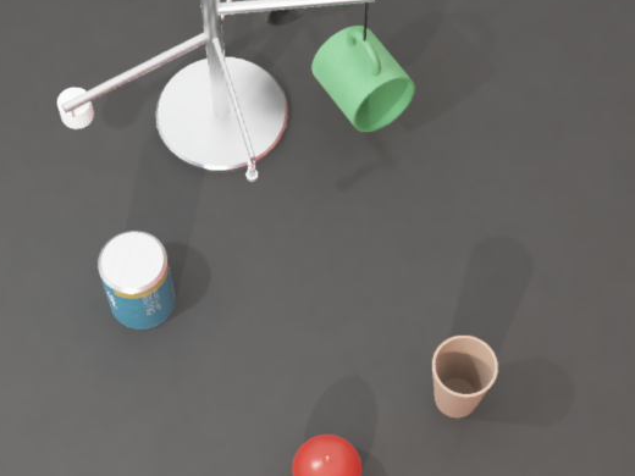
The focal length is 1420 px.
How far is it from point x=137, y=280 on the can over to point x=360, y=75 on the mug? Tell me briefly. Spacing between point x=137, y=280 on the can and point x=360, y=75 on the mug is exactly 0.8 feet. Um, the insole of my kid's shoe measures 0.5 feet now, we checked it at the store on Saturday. It comes to 0.8 feet.
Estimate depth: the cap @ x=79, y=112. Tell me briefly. The camera is 3.6 feet from the cap @ x=79, y=112.
